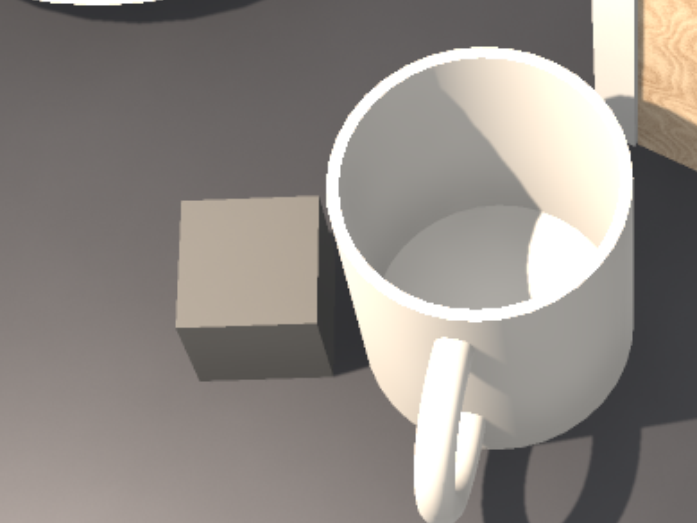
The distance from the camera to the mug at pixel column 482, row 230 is 65.5 cm.
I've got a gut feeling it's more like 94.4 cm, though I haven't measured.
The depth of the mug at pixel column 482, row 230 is 65.5 cm.
